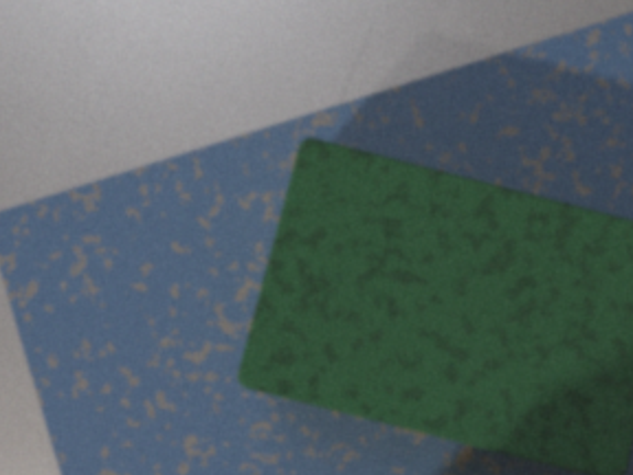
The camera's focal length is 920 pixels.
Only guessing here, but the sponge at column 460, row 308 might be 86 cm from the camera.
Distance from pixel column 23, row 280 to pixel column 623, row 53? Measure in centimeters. 20
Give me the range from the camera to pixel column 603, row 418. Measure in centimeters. 24
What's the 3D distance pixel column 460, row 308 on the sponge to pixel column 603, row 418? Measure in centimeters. 5
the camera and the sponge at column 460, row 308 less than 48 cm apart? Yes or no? Yes.
